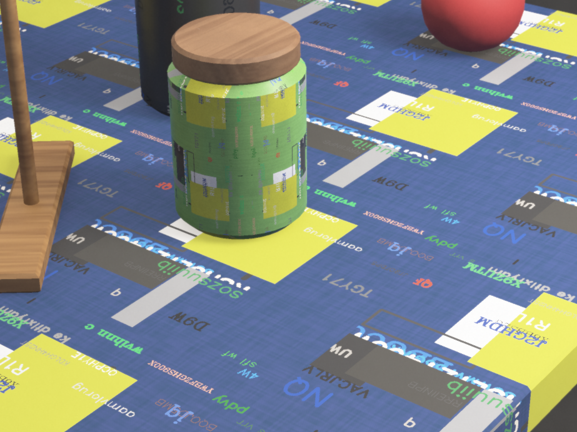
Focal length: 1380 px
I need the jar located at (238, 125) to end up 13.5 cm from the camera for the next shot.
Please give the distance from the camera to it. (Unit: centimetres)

about 72.8 cm

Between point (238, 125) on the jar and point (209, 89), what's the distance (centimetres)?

about 2.4 cm

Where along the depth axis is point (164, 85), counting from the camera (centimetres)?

about 89.2 cm

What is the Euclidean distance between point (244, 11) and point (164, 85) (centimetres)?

about 7.1 cm

